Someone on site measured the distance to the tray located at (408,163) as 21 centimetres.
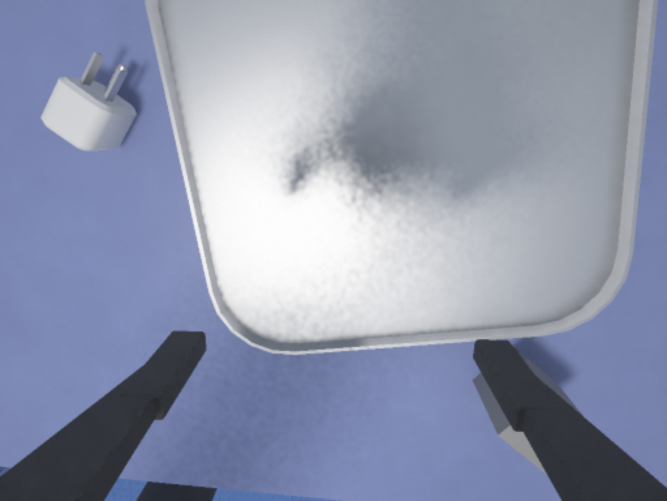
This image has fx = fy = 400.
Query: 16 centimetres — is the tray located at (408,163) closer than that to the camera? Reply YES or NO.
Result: NO.
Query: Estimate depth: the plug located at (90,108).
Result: The camera is 18.2 centimetres from the plug located at (90,108).
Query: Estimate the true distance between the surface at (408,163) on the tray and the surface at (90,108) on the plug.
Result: Straight line: 15.5 centimetres.
